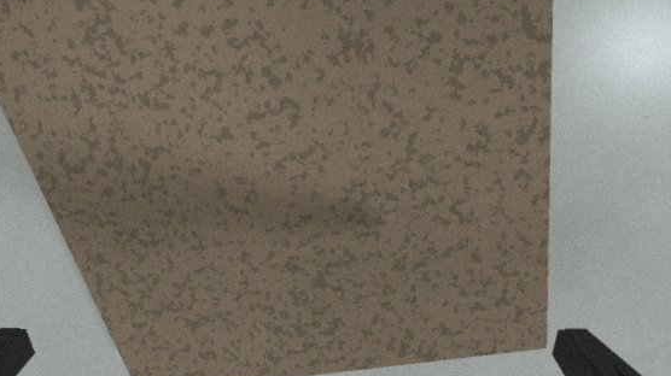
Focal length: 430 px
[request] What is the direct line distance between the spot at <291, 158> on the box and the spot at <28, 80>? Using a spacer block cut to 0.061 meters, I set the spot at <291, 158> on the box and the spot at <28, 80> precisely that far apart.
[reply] 0.061 meters
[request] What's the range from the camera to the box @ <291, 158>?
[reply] 0.101 meters
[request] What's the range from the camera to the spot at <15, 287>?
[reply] 0.144 meters
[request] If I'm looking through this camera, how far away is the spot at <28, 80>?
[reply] 0.094 meters
